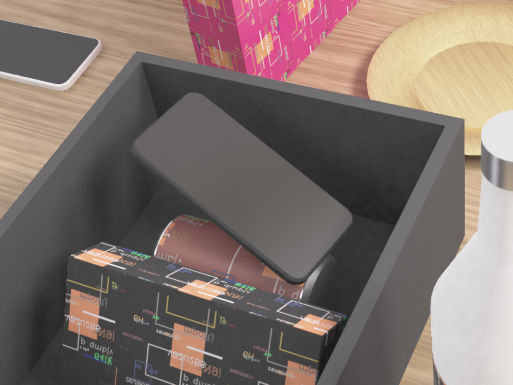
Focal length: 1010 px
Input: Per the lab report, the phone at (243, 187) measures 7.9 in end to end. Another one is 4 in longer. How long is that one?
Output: 11.9 in.
